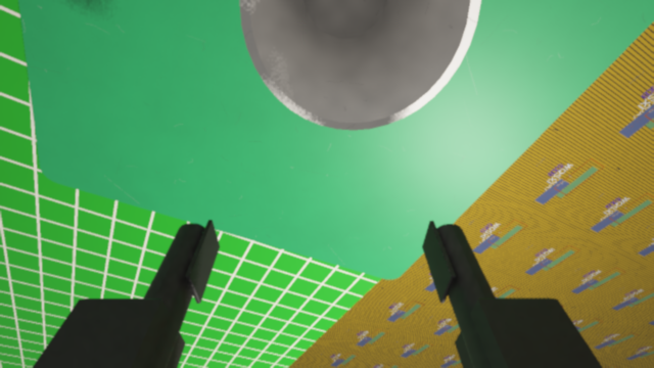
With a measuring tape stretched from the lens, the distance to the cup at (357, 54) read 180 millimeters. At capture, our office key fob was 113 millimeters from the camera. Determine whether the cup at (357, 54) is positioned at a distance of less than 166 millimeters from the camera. no
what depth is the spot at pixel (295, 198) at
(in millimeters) around 289 millimeters
